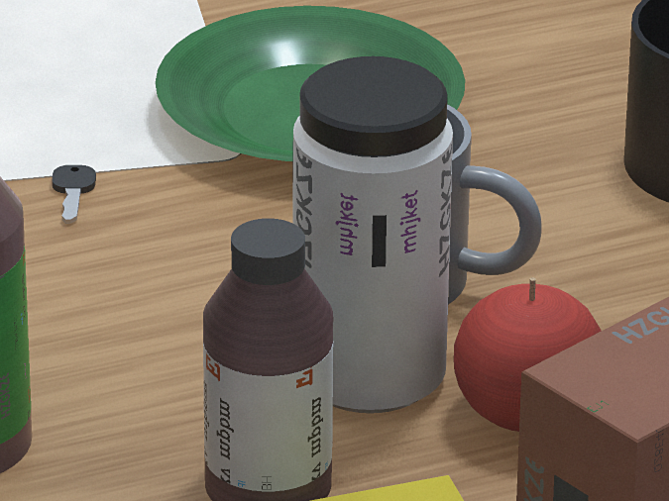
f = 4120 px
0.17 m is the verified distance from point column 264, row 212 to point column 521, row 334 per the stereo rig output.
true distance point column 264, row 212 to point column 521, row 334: 0.17 m
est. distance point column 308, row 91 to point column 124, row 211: 0.17 m
